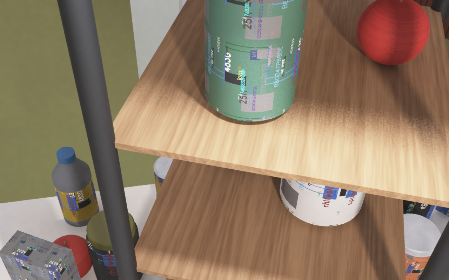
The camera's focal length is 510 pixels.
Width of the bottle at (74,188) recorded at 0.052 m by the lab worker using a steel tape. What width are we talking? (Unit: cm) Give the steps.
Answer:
True size: about 5.2 cm, as given
No estimate is needed, so the answer is 5.2 cm.
